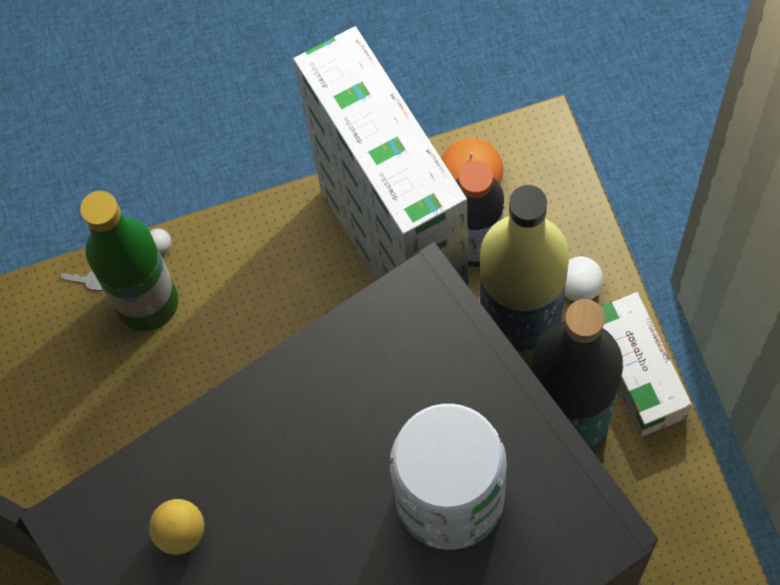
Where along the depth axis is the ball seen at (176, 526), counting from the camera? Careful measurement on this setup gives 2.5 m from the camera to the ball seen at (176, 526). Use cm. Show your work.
Depth ~ 250.0 cm (from the question)
There's nothing to calculate: the depth is 250.0 cm.
